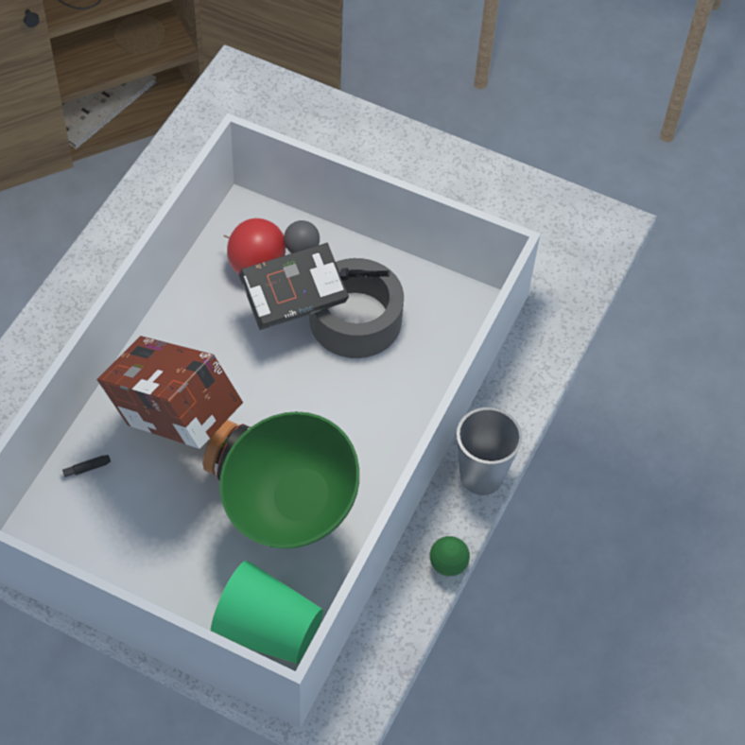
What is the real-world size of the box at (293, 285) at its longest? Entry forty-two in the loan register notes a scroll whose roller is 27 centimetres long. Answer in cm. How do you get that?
Distance from the camera: about 183.5 cm
Endpoints: (248, 300), (339, 271)
Apparent span = sqrt((339 - 248)^2 + (300 - 271)^2) = 96 px
Focal length: about 1620 px
True span = distance from the camera * apparent span / focal length = 183.5 * 96 / 1620 = 10.9 cm
